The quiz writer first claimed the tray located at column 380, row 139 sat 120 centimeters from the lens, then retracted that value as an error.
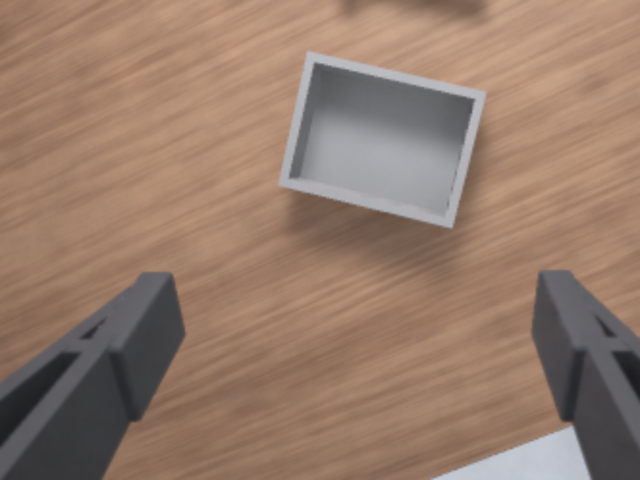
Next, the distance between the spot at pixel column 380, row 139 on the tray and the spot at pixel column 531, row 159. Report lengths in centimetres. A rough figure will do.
10
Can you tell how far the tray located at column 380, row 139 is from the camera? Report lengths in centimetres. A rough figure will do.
36
